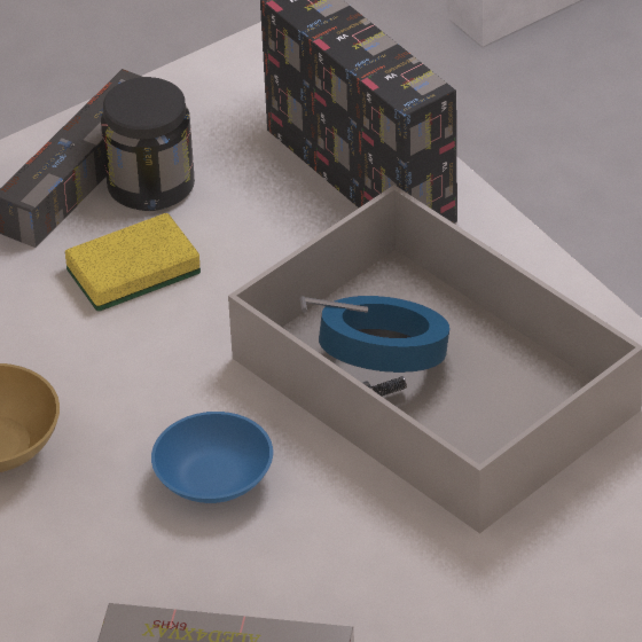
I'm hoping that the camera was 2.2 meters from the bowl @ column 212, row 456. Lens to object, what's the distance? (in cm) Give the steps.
True span ≈ 10.0 cm
Endpoints: (151, 457), (272, 457)
Apparent span = 272 − 151 = 121 px
Focal length ≈ 3440 px
Distance from the camera = focal length × true span ÷ apparent span = 3440 × 10.0 ÷ 121 = 284.3 cm
